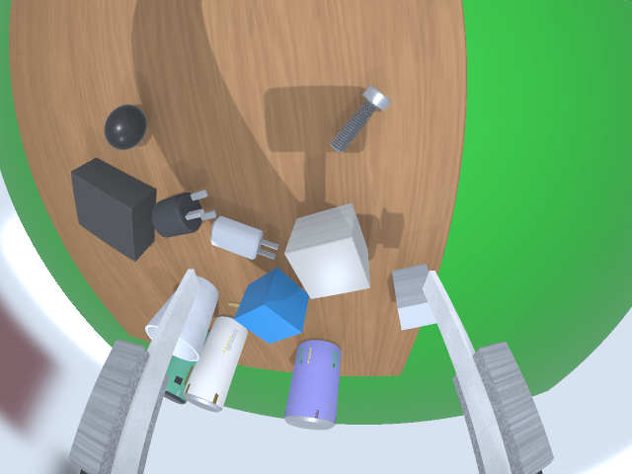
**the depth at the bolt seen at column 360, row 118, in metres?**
Approximately 0.151 metres.

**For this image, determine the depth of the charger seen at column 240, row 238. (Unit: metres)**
Approximately 0.215 metres.

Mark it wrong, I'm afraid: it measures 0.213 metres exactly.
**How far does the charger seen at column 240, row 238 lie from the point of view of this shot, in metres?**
0.213 metres.

